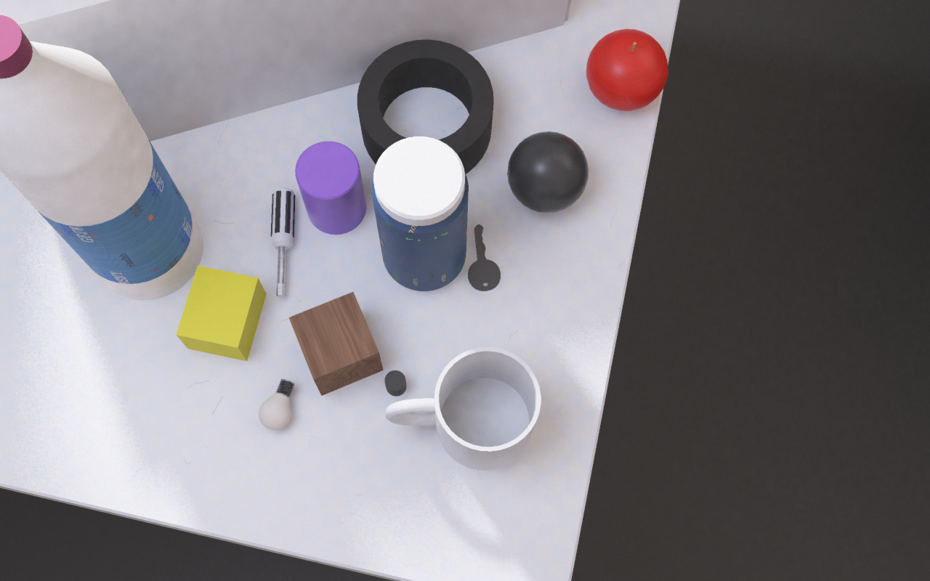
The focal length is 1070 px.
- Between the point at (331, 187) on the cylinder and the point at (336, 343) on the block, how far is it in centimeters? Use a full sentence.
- A string stretched from the point at (336, 343) on the block to the point at (331, 187) on the cylinder would measure 11.8 centimetres.
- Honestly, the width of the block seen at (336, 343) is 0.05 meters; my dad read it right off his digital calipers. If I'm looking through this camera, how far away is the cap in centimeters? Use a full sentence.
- The camera depth at the cap is 79.6 centimetres.
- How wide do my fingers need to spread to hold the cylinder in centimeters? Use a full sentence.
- The cylinder measures 4.6 centimetres across.
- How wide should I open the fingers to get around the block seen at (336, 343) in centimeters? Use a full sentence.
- The span of the block seen at (336, 343) from edge to edge is 5 centimetres.
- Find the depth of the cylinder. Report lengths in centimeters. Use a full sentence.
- Relative to the camera, the cylinder sits at a depth of 78.9 centimetres.
